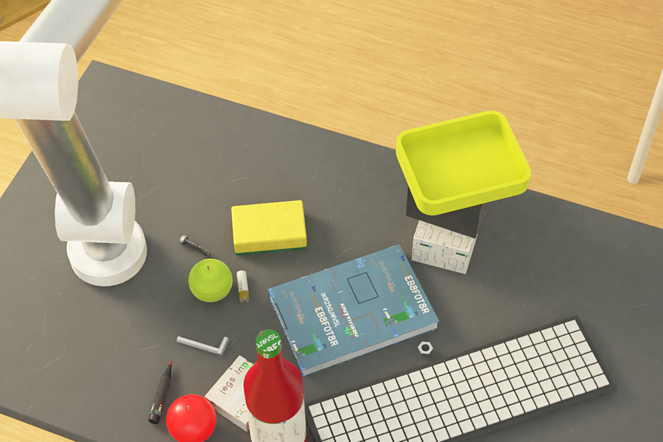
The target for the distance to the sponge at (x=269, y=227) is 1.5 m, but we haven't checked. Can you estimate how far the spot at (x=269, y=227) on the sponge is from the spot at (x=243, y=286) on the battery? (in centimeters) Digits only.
10
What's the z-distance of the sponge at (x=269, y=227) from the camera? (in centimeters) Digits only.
184
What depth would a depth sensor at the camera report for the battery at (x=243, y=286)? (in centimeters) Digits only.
181
